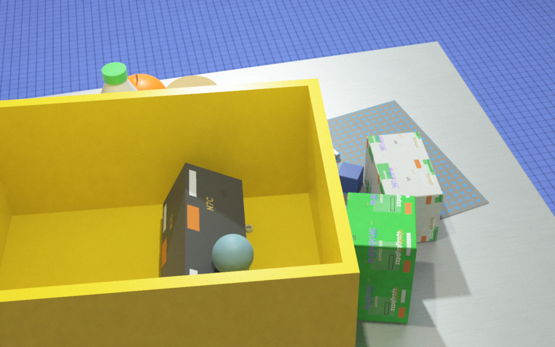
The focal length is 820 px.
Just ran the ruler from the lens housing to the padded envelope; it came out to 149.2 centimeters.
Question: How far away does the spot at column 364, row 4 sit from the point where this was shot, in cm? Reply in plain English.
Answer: 278.5 centimeters.

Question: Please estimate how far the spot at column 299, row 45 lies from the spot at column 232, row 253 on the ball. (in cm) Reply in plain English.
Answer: About 185.9 centimeters, straight-line.

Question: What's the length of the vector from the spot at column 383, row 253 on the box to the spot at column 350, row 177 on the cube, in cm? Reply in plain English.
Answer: I'd say 22 centimeters.

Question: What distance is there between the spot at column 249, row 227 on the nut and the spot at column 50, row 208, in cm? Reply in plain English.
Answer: Looks like 25.1 centimeters.

